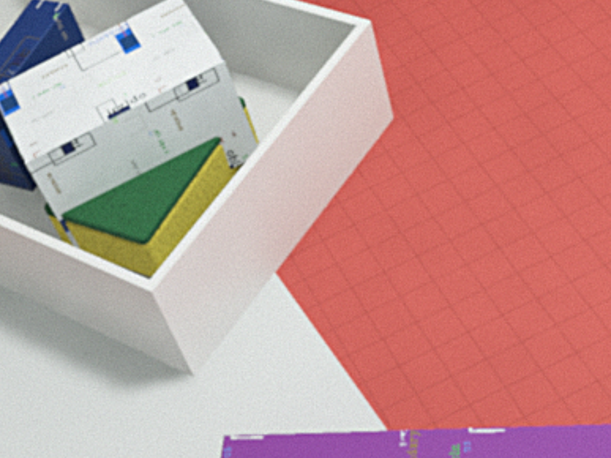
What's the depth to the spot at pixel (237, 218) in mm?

692 mm

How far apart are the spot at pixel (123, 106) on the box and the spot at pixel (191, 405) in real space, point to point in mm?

163 mm

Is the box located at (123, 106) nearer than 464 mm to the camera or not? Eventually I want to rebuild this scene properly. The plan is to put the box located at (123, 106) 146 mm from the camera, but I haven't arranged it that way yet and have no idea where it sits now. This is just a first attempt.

No

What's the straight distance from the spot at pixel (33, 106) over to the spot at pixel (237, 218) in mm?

140 mm

